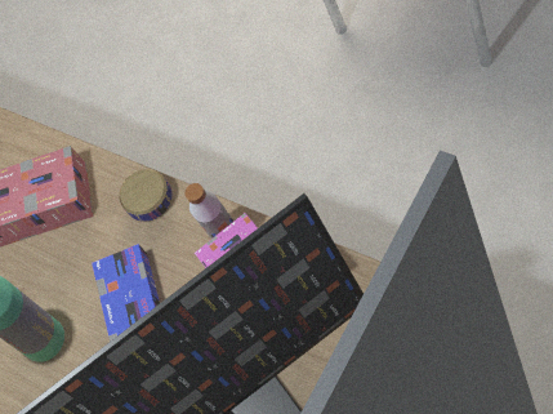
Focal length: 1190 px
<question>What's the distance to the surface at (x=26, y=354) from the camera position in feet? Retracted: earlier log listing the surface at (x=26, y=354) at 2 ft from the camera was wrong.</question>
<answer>6.2 ft</answer>
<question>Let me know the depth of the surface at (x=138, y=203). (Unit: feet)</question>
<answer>6.4 ft</answer>
